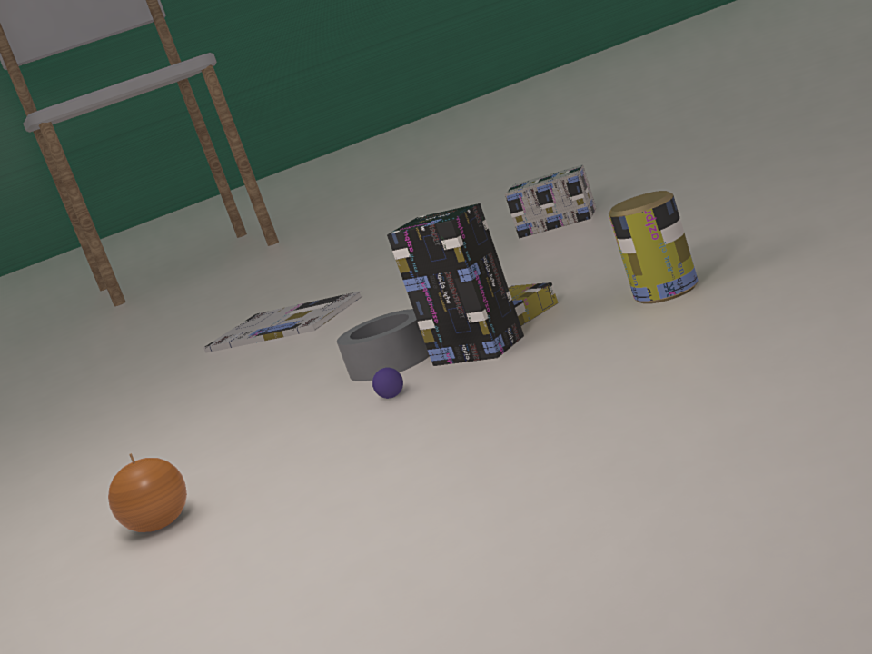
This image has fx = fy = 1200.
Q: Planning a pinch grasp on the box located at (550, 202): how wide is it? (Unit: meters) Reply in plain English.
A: The box located at (550, 202) measures 0.08 m across.
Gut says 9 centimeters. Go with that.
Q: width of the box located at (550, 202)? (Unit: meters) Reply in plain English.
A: For the box located at (550, 202), the width is 0.08 m.
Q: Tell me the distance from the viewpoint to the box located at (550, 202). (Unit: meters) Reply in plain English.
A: The camera sees the box located at (550, 202) at a depth of 1.89 m.
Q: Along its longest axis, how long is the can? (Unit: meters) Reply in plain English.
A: The span of the can along its longest direction is 0.12 m.
